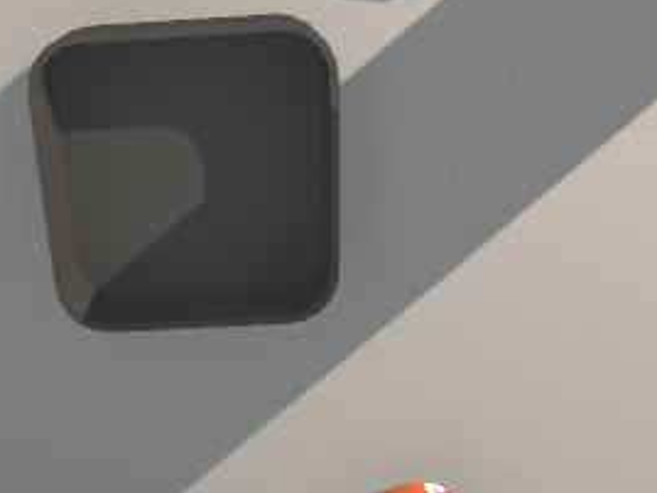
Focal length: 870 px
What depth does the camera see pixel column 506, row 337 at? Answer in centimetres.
The range from the camera to pixel column 506, row 337 is 43.4 cm.

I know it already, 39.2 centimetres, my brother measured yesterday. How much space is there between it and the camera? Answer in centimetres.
Measured from the camera, pixel column 506, row 337 is 39.2 cm away.

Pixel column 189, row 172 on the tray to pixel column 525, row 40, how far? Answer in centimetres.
Measured point to point, pixel column 189, row 172 on the tray and pixel column 525, row 40 are 13.7 cm apart.

